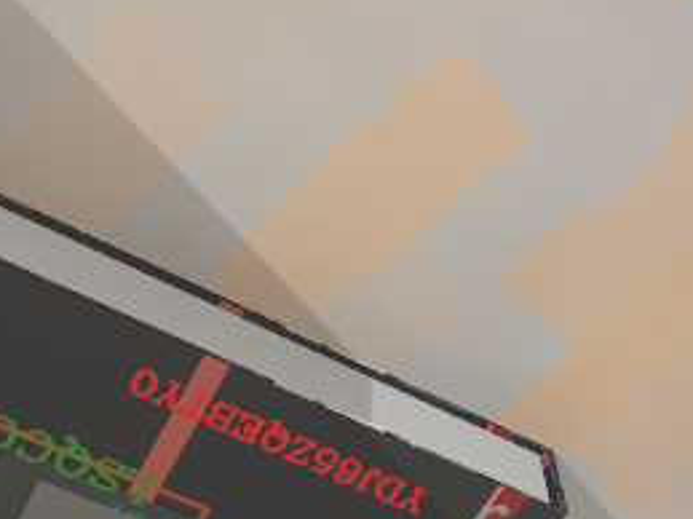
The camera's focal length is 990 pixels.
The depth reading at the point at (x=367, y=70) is 0.174 m.
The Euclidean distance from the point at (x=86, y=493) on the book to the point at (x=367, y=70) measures 0.096 m.
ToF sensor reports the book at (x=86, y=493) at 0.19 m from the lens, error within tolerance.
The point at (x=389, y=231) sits 0.186 m from the camera.
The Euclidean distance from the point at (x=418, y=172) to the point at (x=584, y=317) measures 0.045 m.
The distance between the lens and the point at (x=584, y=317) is 0.193 m.
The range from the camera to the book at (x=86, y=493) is 0.19 m.
